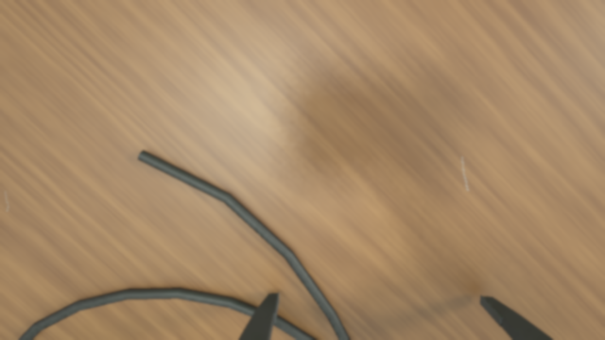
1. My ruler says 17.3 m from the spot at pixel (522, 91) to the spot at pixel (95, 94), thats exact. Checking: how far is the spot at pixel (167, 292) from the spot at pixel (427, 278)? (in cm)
11.2 cm
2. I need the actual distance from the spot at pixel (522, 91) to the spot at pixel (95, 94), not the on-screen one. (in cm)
17.3 m can't be right. It looks like about 17.3 cm.
